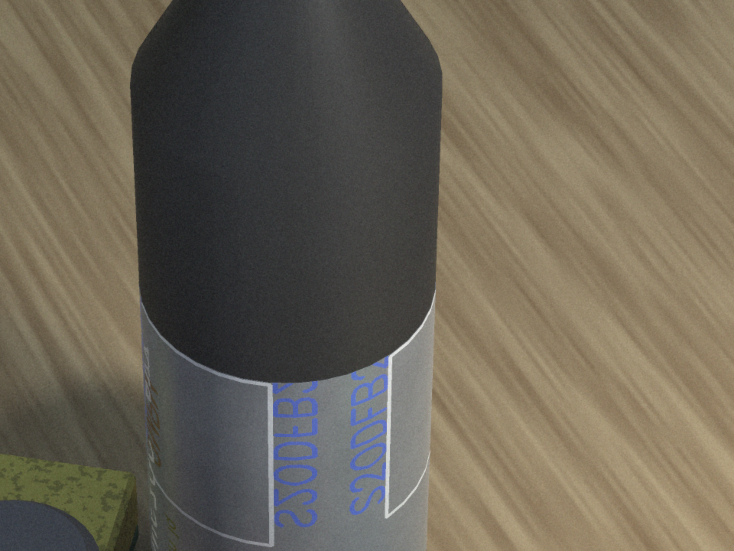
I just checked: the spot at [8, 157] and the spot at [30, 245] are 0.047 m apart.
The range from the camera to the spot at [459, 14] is 1.321 m.
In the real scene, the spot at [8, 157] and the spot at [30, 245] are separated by 0.047 m, point to point.
